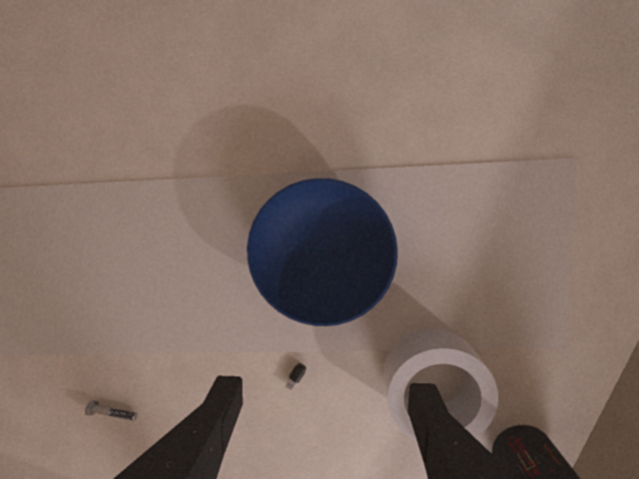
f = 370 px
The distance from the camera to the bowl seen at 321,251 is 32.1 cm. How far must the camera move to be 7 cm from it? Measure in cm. That would be 25.1 cm.
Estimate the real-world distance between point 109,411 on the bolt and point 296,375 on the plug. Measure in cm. 18.9 cm
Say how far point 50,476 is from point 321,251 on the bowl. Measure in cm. It comes to 37.8 cm.
